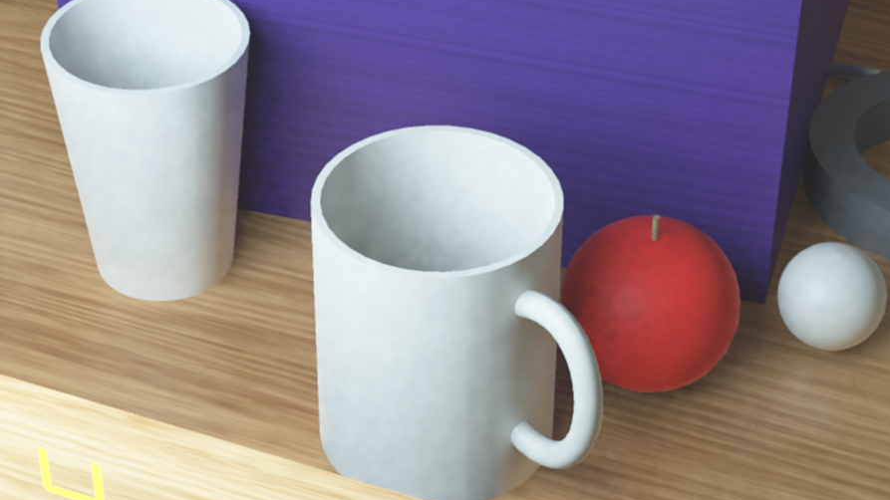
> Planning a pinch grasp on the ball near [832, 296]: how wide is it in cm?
4.2 cm
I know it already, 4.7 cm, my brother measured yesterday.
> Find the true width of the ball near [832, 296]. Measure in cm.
4.7 cm
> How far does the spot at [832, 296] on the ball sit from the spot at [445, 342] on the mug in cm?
19.8 cm
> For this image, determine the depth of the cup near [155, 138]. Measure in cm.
98.1 cm
